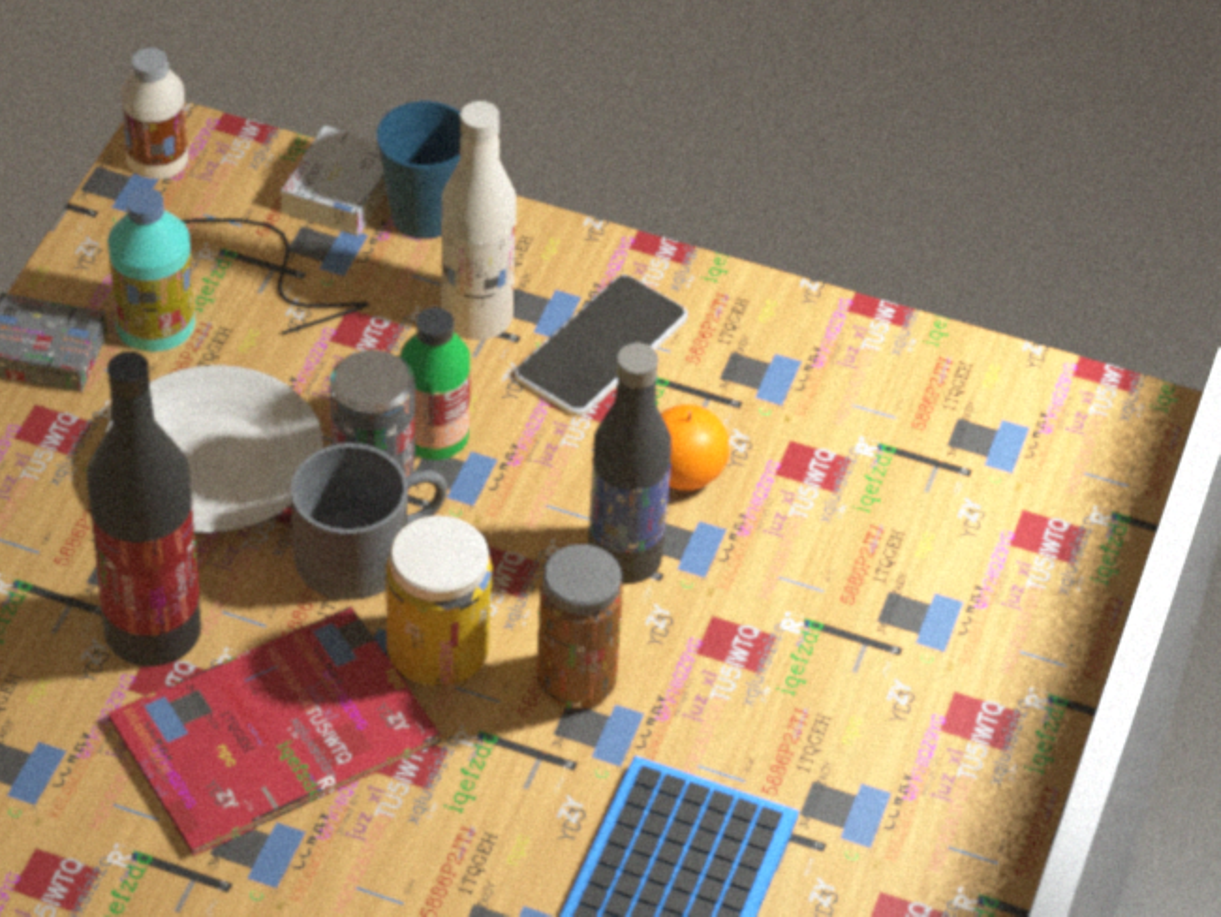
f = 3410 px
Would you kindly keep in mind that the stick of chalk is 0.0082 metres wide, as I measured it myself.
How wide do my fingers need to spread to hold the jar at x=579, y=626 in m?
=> 0.06
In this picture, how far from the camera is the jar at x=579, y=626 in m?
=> 2.52
